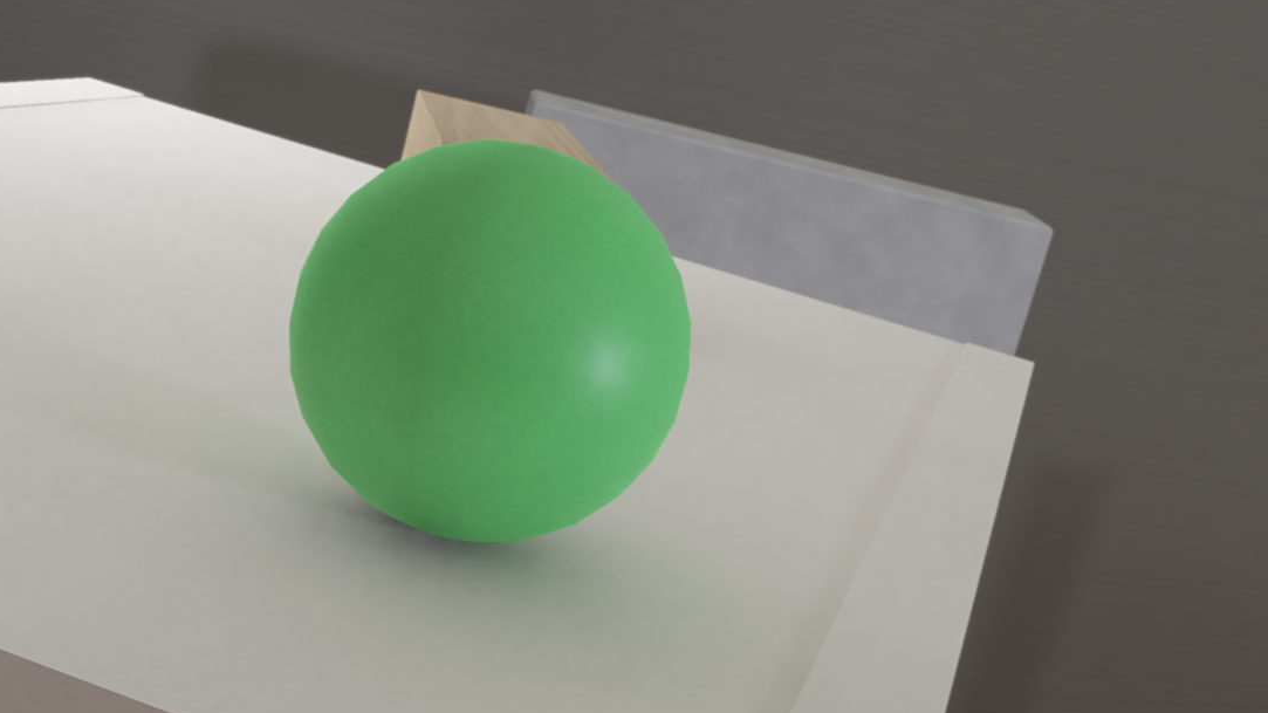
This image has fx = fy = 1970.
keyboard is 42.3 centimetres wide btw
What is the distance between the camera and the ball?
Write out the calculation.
Real size ≈ 4.6 cm
Endpoints: (289, 340), (690, 340)
Size in the image = 690 - 289 = 401 px
Distance = focal length × real size / size in the image = 1970 × 4.6 / 401 = 22.6 cm
